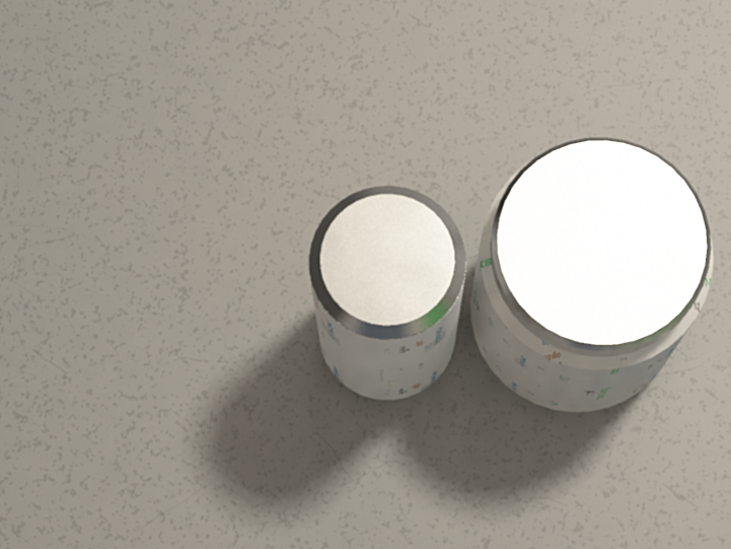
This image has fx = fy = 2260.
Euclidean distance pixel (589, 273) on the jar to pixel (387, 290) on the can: 7.1 cm
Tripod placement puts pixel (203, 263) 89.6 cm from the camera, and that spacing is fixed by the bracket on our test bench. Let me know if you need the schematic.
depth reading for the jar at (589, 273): 77.1 cm
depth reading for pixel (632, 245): 77.3 cm
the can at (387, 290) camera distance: 75.6 cm
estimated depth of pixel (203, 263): 89.6 cm
